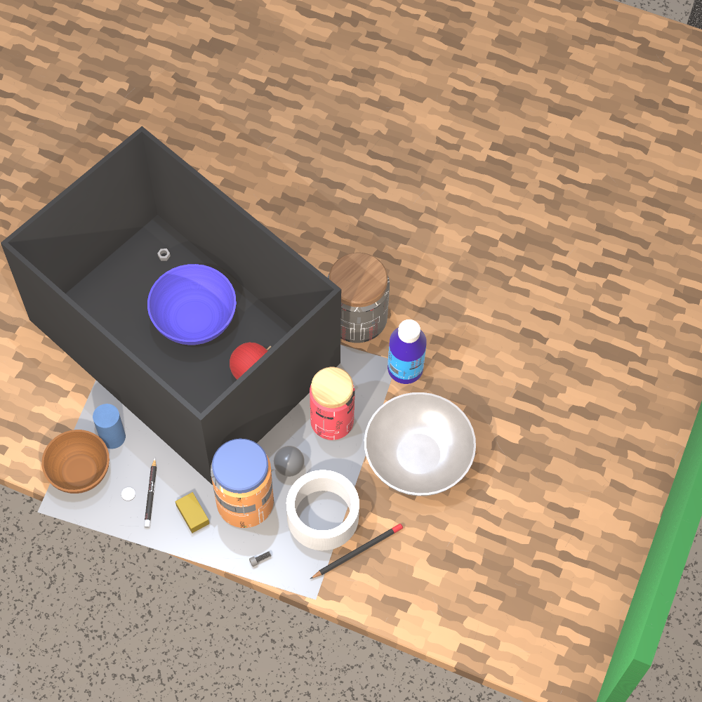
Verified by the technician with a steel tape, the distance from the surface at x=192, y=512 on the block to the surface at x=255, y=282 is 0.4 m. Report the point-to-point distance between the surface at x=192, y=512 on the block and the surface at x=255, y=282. 0.4 m
